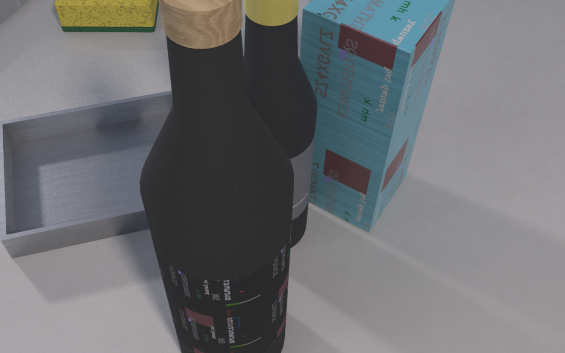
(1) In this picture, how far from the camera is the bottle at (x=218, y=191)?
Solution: 29.2 centimetres
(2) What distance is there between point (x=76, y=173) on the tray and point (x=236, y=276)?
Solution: 27.4 centimetres
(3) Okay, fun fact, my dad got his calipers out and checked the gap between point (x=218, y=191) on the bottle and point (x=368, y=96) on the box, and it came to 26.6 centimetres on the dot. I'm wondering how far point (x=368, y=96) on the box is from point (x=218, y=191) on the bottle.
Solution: 26.6 centimetres
